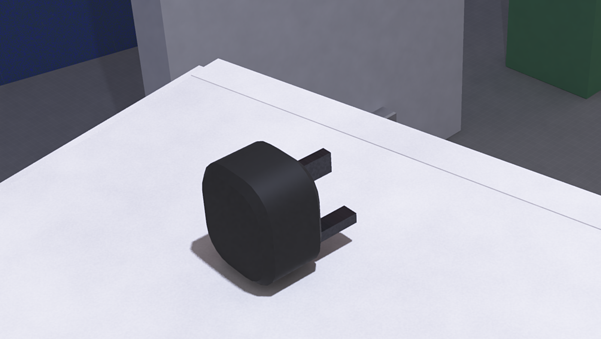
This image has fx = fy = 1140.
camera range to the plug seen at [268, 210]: 355 mm
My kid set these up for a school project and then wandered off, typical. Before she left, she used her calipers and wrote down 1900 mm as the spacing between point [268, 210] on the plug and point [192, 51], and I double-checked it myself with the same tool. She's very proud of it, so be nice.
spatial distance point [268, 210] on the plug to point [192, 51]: 1900 mm
